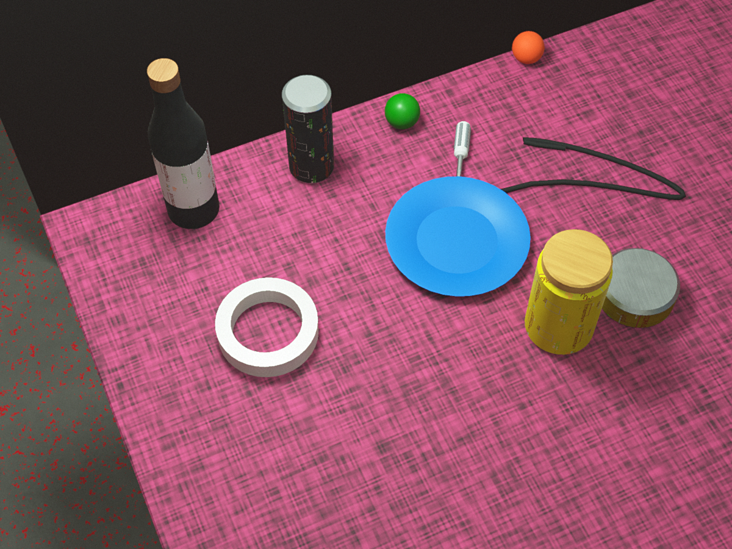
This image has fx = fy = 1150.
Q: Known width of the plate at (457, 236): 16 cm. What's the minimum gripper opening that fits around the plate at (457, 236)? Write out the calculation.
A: Actual size ≈ 16.0 cm (given)
Answer: 16.0 cm
